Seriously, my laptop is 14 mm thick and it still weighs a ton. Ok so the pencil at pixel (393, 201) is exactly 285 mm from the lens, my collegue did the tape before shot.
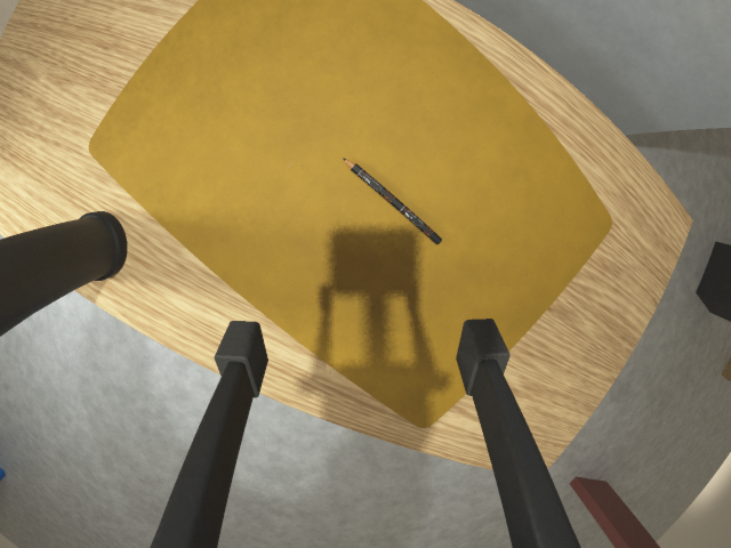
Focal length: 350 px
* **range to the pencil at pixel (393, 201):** 285 mm
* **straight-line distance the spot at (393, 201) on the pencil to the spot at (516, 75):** 177 mm
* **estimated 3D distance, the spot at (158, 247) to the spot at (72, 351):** 872 mm
